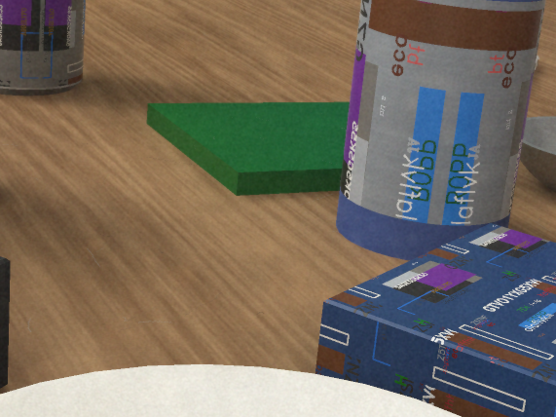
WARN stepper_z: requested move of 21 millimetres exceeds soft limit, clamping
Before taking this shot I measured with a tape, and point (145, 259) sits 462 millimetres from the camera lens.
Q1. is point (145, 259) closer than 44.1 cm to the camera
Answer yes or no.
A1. no

